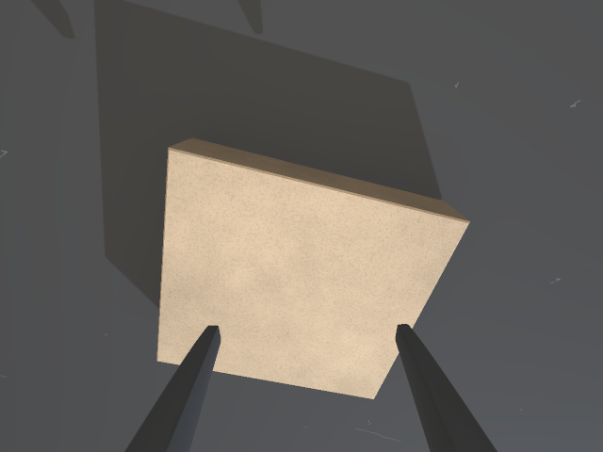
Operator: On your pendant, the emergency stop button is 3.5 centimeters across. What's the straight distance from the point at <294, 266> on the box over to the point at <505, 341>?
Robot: 16.1 centimeters
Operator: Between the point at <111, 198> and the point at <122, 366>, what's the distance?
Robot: 13 centimeters
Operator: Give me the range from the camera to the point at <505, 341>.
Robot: 19.2 centimeters
